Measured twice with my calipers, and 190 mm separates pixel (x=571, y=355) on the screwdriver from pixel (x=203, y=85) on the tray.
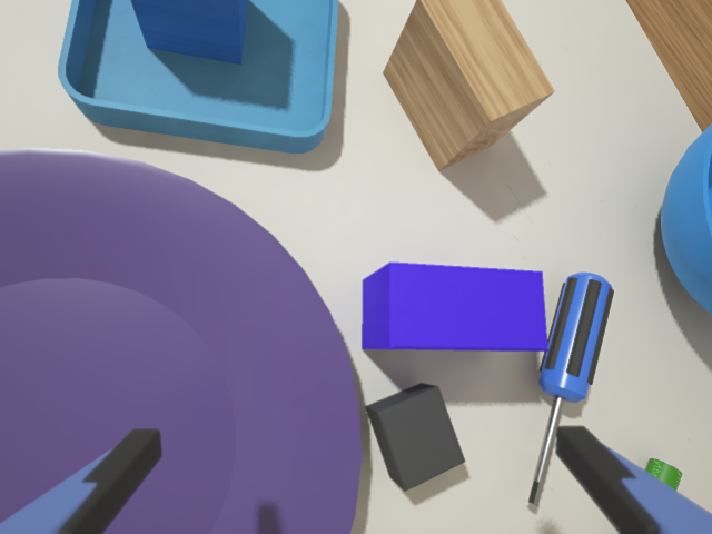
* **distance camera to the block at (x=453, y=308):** 146 mm.
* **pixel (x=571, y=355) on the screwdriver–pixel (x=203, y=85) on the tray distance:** 190 mm.
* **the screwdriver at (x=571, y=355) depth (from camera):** 178 mm.
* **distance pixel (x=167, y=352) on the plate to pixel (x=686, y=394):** 238 mm.
